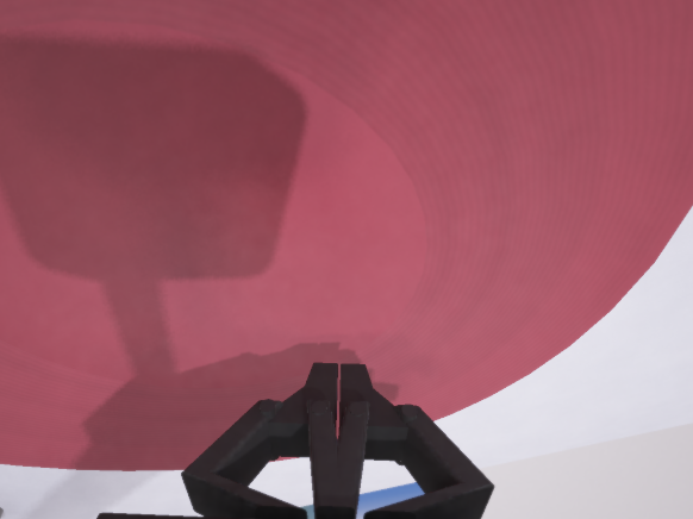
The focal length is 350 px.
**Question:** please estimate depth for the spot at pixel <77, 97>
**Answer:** approx. 0.06 m

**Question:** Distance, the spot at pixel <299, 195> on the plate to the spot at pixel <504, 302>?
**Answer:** approx. 0.08 m

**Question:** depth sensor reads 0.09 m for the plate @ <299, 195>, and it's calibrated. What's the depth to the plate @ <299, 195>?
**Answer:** 0.09 m

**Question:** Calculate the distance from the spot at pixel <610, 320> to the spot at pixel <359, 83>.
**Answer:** approx. 0.18 m

